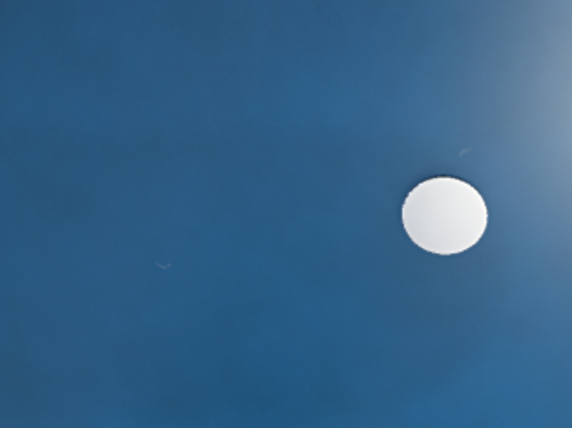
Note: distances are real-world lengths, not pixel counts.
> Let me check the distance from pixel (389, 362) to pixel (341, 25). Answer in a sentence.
The 3D distance between pixel (389, 362) and pixel (341, 25) comes to 4 inches.
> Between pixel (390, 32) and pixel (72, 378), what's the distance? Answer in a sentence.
In the real scene, pixel (390, 32) and pixel (72, 378) are separated by 7 inches, point to point.
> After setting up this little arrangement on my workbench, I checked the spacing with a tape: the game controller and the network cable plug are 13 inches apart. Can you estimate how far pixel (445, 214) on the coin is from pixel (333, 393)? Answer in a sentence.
The 3D distance between pixel (445, 214) on the coin and pixel (333, 393) comes to 3 inches.
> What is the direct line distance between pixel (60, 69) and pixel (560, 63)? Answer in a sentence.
The direct distance between pixel (60, 69) and pixel (560, 63) works out to 5 inches.
